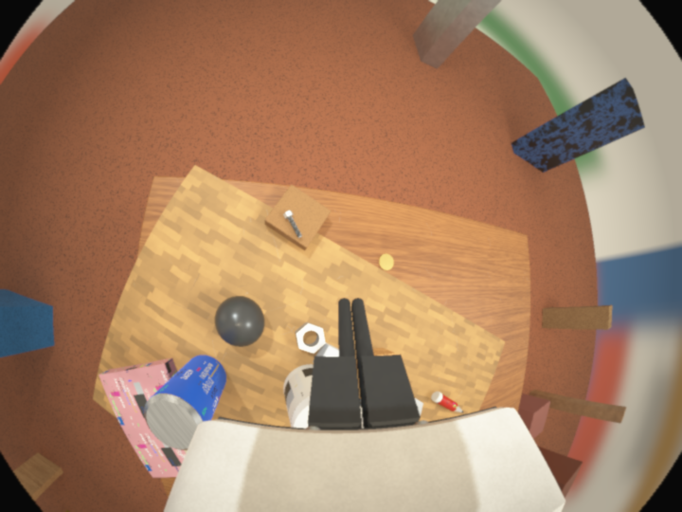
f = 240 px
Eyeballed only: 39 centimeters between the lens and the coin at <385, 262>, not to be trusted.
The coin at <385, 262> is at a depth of 33.8 centimeters.
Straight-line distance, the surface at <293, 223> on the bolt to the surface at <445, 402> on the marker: 35.6 centimeters.
